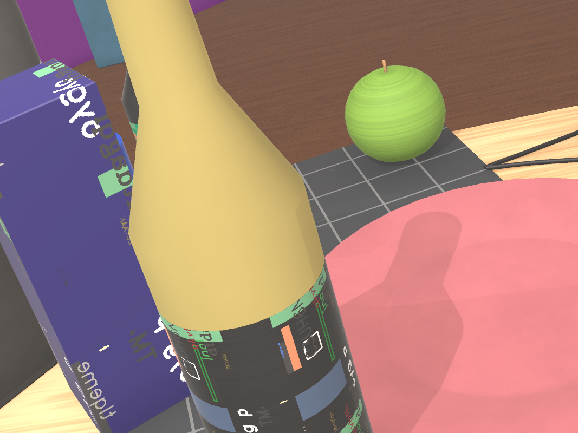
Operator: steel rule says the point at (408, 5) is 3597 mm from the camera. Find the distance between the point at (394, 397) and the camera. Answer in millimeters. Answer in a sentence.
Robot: The camera is 513 mm from the point at (394, 397).
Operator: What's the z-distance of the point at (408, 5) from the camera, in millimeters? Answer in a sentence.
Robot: That's 3597 mm.
